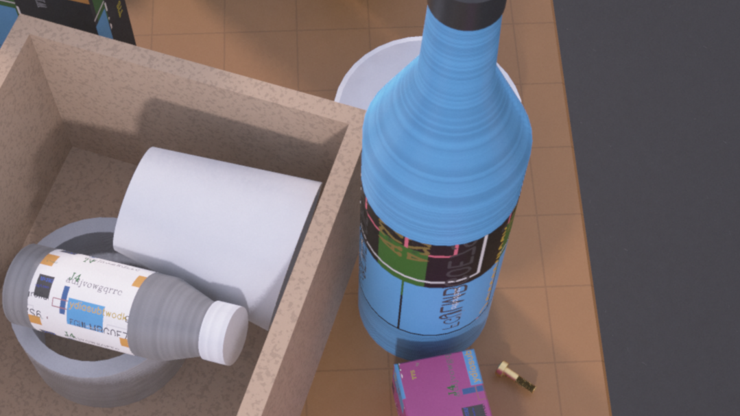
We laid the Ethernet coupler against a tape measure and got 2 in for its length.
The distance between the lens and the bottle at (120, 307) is 24 in.
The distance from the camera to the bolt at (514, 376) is 27.3 in.
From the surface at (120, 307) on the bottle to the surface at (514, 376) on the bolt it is 8.8 in.
